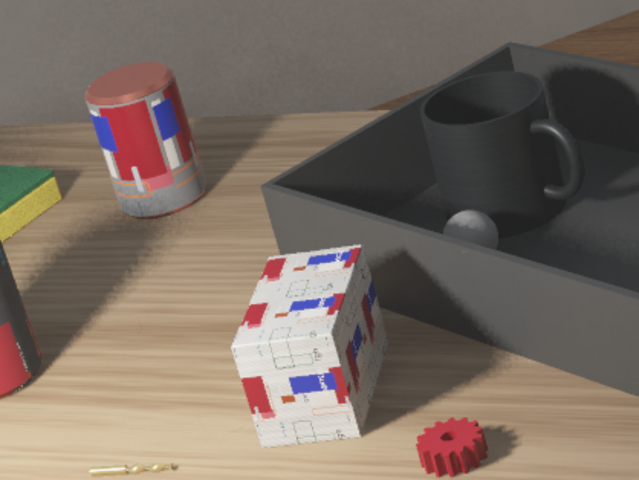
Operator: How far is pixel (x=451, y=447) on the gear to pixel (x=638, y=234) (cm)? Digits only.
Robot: 29
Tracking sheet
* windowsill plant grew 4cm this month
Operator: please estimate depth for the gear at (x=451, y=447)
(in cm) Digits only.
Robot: 127
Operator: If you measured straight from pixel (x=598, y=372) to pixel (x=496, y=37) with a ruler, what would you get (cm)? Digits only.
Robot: 287
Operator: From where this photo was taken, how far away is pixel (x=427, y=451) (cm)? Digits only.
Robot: 128
